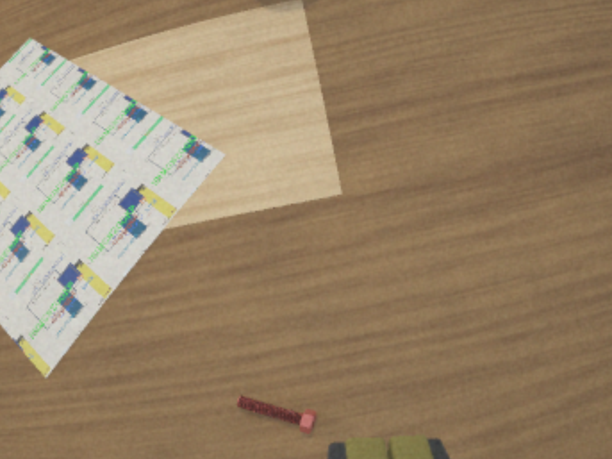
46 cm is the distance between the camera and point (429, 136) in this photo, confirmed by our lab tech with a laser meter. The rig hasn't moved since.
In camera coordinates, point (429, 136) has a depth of 46 cm.
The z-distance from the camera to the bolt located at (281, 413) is 37.2 cm.
